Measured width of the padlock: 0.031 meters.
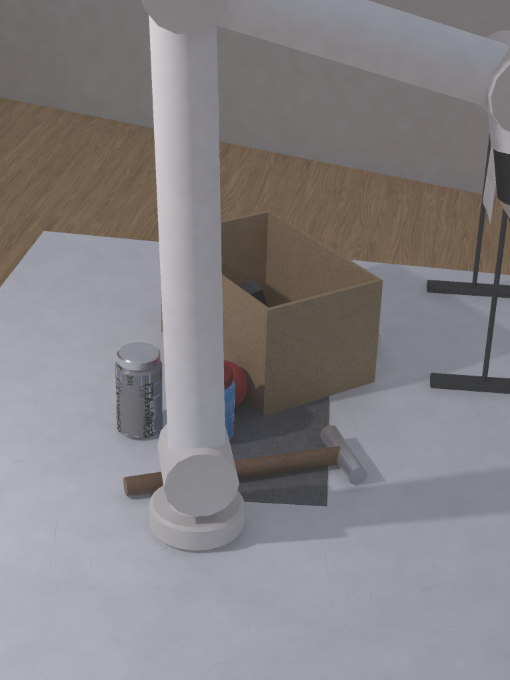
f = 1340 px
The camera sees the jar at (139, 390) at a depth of 1.82 meters.
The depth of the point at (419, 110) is 4.51 meters.
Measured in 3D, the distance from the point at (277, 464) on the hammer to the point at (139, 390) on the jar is 0.21 meters.
